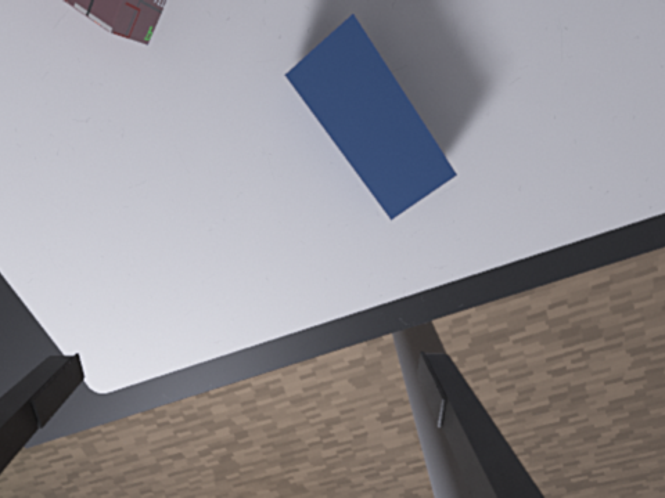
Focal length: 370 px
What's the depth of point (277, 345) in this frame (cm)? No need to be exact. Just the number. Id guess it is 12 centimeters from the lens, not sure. 33
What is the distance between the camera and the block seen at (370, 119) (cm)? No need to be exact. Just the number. 22
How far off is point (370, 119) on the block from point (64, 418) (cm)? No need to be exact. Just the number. 41
